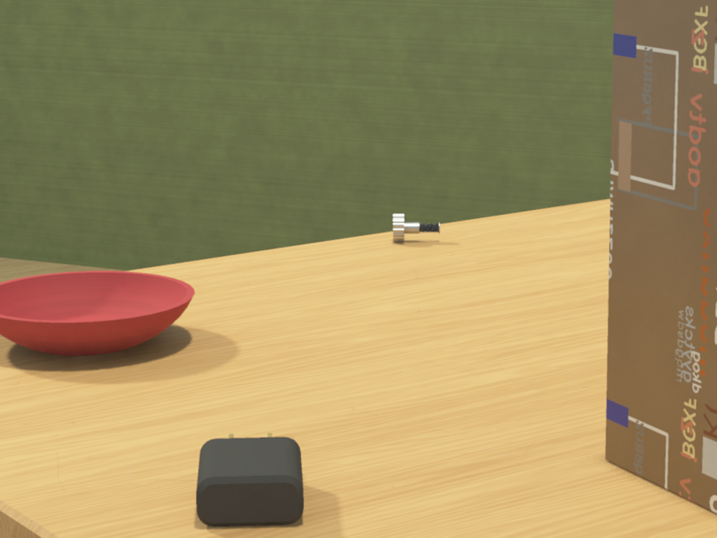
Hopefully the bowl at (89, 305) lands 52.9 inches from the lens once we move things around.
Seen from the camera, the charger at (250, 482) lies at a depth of 22.9 inches.
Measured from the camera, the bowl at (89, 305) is 32.6 inches away.
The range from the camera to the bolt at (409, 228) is 38.8 inches.
